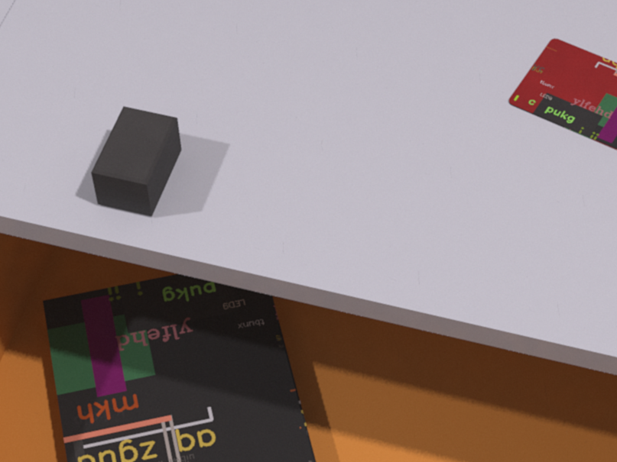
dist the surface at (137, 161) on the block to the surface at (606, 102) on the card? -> Approximately 241 millimeters
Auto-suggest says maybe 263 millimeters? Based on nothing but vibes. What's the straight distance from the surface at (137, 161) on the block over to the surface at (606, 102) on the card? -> Approximately 241 millimeters
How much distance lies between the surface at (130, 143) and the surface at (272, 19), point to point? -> Approximately 130 millimeters
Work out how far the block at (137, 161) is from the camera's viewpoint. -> Approximately 721 millimeters
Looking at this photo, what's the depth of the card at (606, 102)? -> Approximately 773 millimeters
